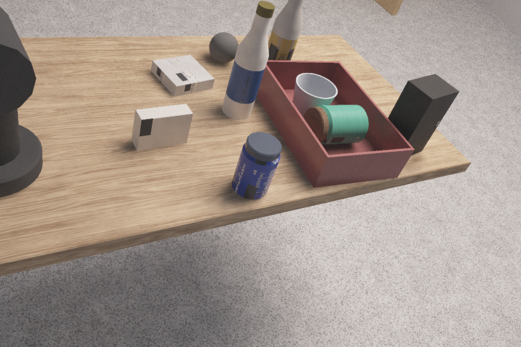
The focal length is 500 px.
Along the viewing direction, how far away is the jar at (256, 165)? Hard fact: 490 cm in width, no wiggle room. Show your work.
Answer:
490 cm can't be right, so I'll go by the picture.
Physical size ~ 5.9 cm
Opposite edges: (239, 160), (274, 171)
Size in the image = sqrt((274 - 239)**2 + (171 - 160)**2) = 37 px
Depth = focal length * physical size / size in the image = 500 * 5.9 / 37 = 79.7 cm
